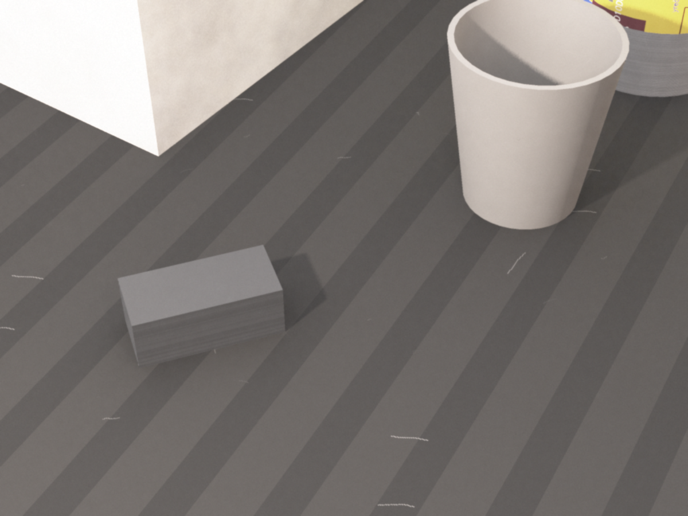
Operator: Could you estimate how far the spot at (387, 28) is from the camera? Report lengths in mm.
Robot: 724 mm
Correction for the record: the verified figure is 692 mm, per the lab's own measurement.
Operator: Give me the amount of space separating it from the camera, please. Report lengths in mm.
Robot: 692 mm
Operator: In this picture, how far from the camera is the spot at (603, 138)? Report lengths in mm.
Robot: 615 mm
